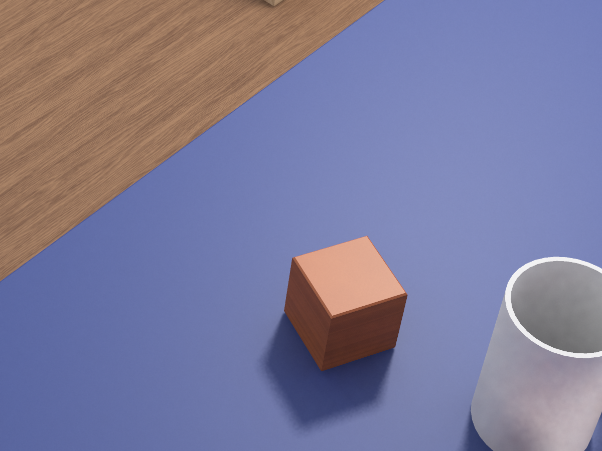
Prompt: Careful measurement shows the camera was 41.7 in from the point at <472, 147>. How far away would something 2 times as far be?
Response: 83.4 in

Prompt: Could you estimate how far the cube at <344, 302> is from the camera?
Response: Around 34.9 in

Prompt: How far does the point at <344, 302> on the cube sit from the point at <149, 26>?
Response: Around 65.1 in

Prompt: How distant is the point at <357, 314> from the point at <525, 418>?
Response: Around 4.3 in

